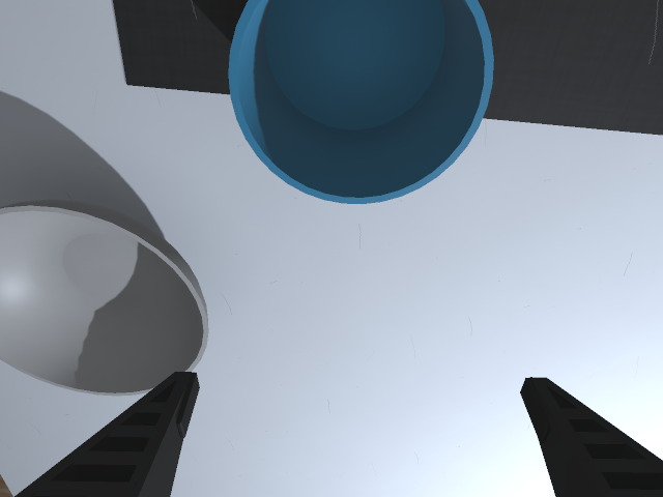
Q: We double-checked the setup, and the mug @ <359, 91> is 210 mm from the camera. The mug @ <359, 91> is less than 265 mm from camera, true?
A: yes
